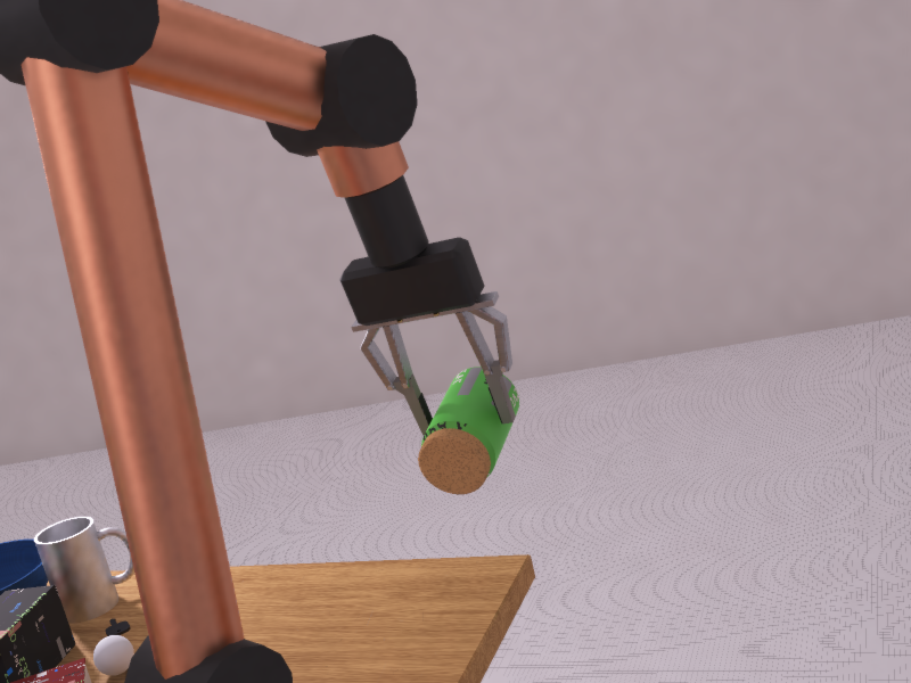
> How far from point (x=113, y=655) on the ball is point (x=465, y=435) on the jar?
46.2 centimetres
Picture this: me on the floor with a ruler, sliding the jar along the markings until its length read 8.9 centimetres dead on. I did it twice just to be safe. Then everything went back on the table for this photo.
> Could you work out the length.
8.9 centimetres
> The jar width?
5.9 centimetres
